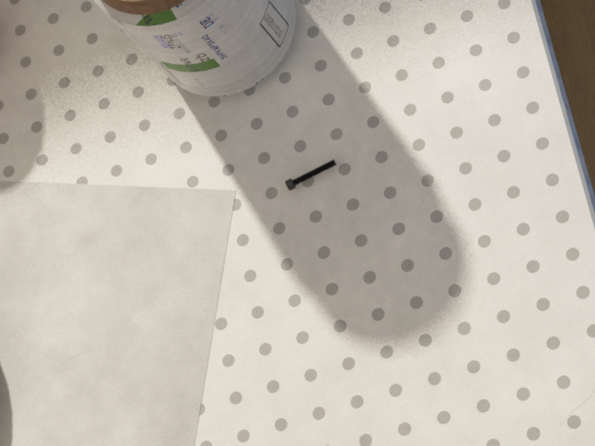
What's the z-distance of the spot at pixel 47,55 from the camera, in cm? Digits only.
126.4
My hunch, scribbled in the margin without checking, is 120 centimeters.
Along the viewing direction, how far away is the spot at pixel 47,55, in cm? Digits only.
126.4
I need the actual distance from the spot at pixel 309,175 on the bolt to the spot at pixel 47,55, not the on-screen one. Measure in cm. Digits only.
19.5
